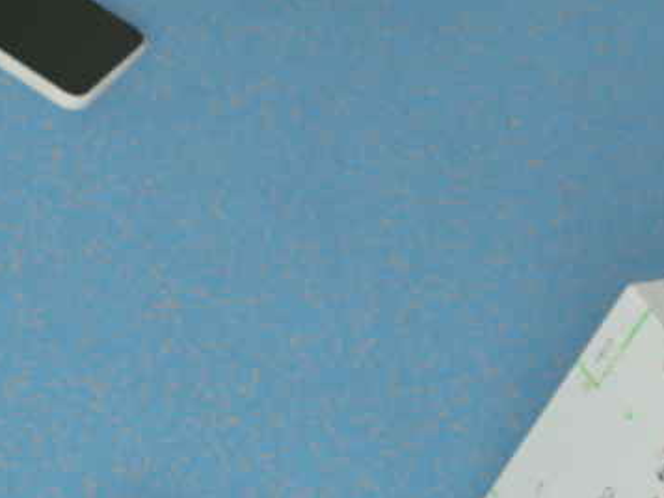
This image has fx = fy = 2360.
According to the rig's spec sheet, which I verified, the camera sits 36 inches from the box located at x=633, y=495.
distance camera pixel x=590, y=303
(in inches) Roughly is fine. 46
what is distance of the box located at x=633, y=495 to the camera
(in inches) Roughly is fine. 36
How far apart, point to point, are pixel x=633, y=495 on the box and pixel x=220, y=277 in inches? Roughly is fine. 10
